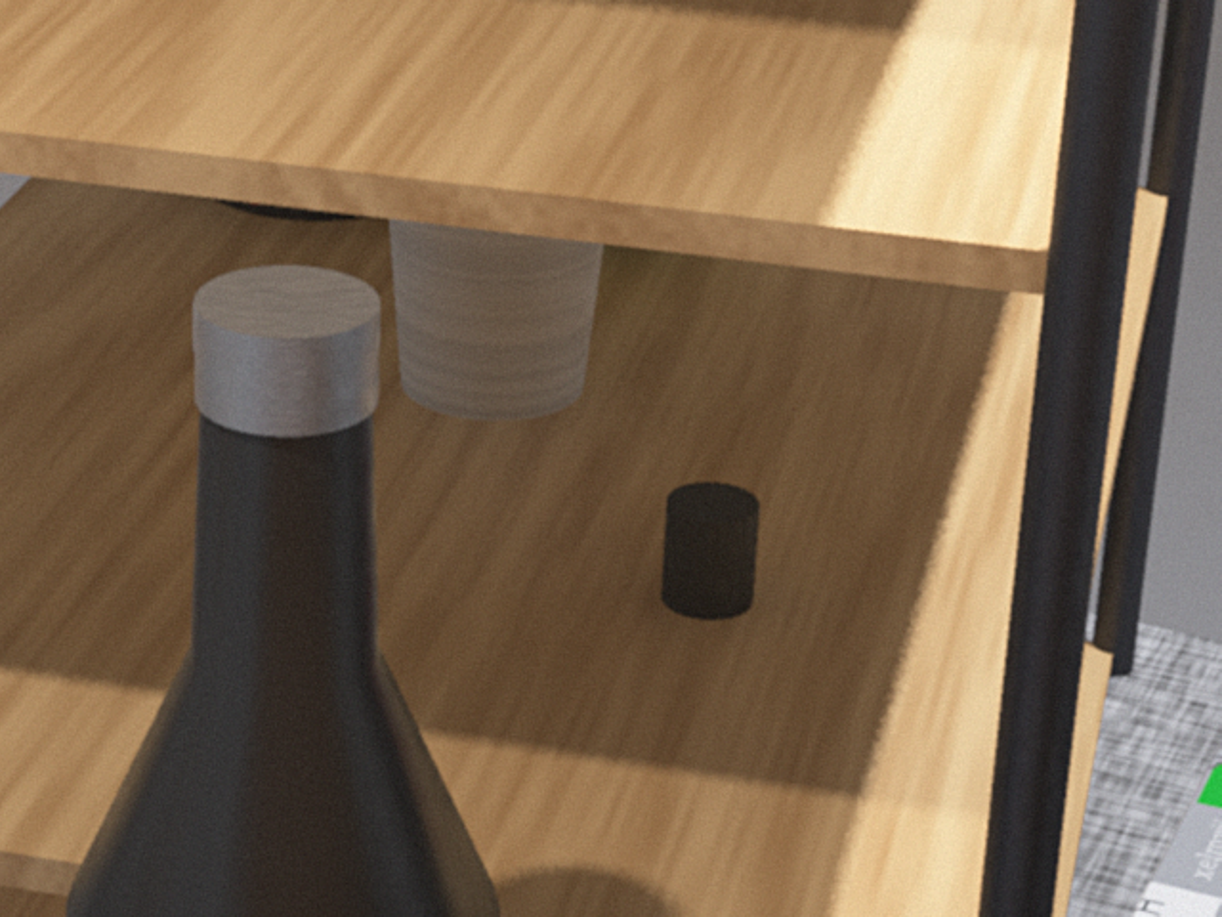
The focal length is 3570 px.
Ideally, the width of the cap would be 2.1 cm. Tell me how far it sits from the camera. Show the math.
Physical size ≈ 2.0 cm
Opposite edges: (663, 548), (755, 553)
Size in pixels = √((755 − 663)² + (553 − 548)²) = 92 px
Distance = focal length × physical size / size in pixels = 3570 × 2.0 / 92 = 77.6 cm
